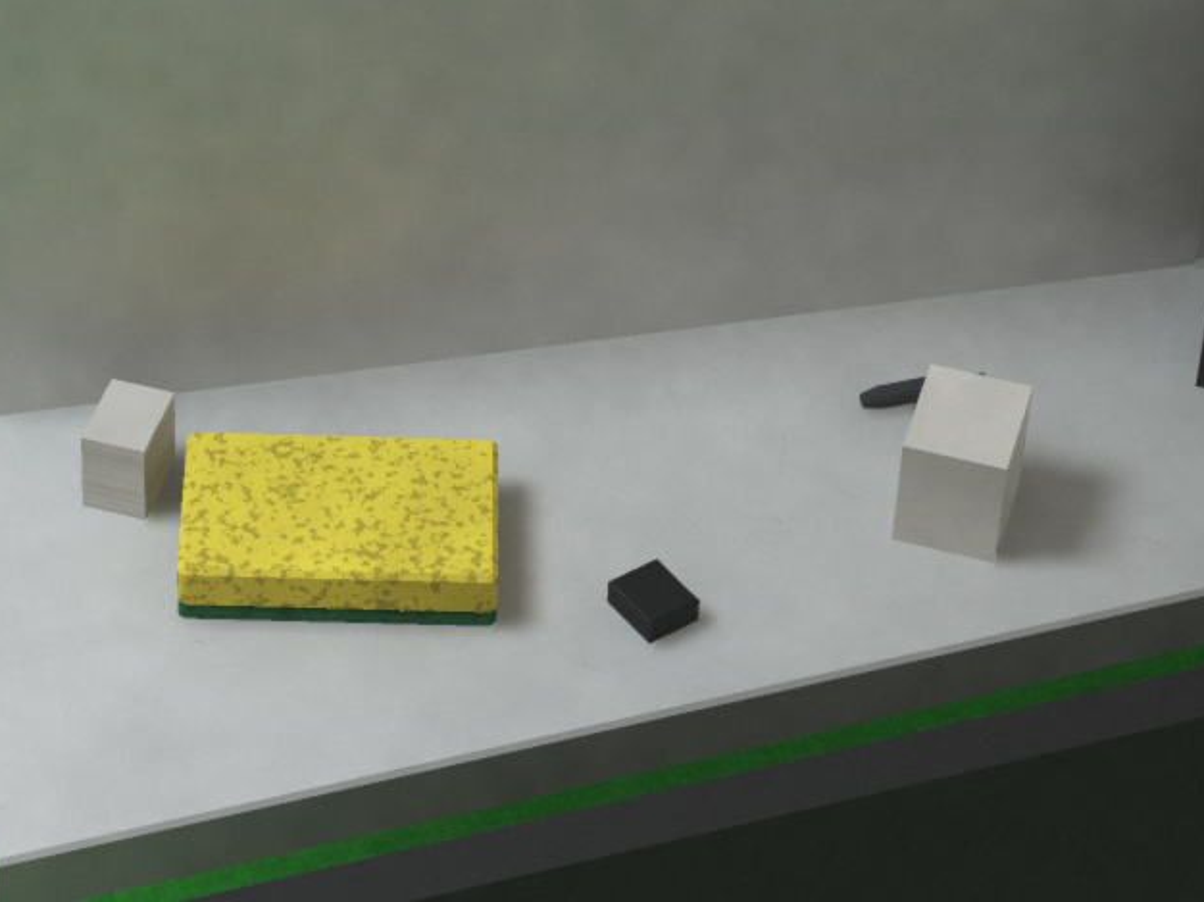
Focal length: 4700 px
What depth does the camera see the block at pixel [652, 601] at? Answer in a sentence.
The block at pixel [652, 601] sits about 1.69 metres away.

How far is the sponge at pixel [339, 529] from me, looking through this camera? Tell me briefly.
Maybe 1.69 metres.

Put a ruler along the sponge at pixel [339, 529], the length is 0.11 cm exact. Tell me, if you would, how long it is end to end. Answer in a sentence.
Roughly 0.11 metres. The 0.11 cm figure must have the wrong number or unit.

